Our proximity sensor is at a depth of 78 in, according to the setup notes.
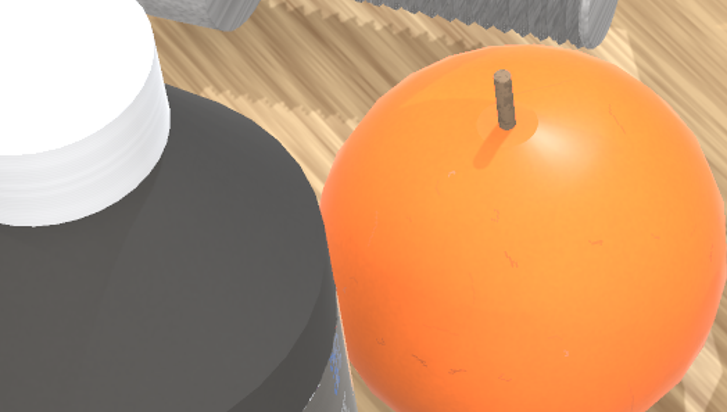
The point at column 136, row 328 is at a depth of 16.2 in.
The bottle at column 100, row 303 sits 16.1 in from the camera.
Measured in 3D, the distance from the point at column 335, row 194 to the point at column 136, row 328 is 3.5 in.
